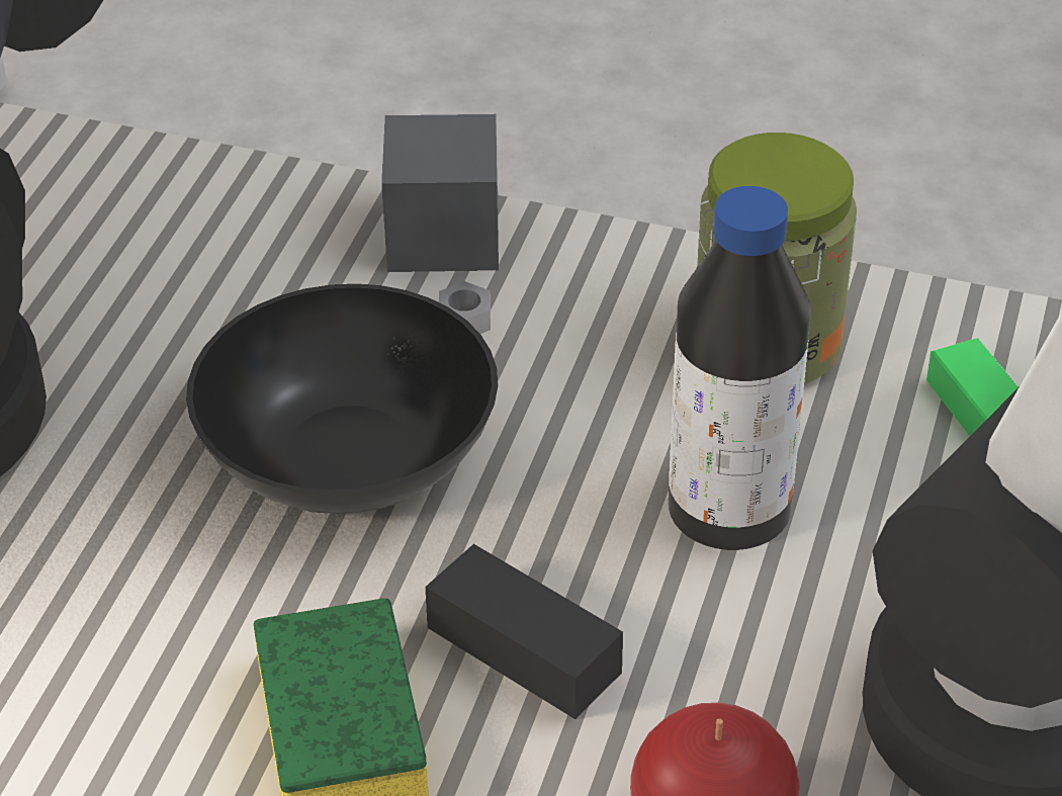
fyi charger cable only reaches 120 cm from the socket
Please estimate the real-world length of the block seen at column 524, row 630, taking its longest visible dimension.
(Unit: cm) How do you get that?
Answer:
Distance from the camera ≈ 97.9 cm
Edges: (438, 576), (611, 683)
Size in pixels = √((611 − 438)² + (683 − 576)²) = 203 px
Focal length ≈ 2290 px
Real size = distance from the camera × size in pixels ÷ focal length = 97.9 × 203 ÷ 2290 = 8.7 cm
